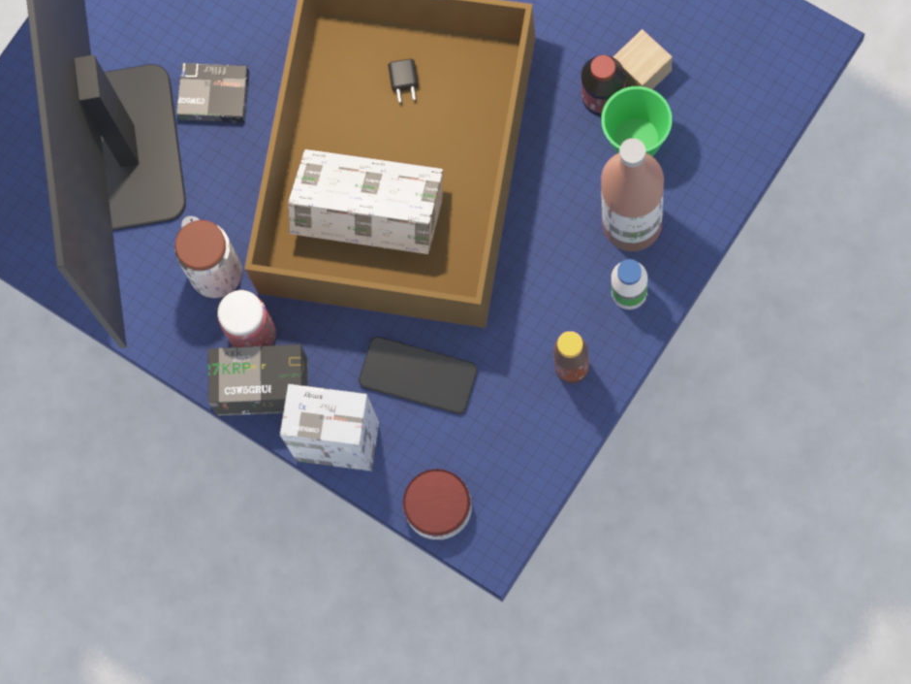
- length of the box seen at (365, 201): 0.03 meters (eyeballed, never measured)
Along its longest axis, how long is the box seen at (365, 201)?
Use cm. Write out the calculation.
Distance from the camera ≈ 329.1 cm
Edge pixels: (292, 190), (438, 212)
Apparent span = √((438 − 292)² + (212 − 190)²) = 148 px
Focal length ≈ 2590 px
True span = distance from the camera × apparent span / focal length = 329.1 × 148 / 2590 = 18.8 cm
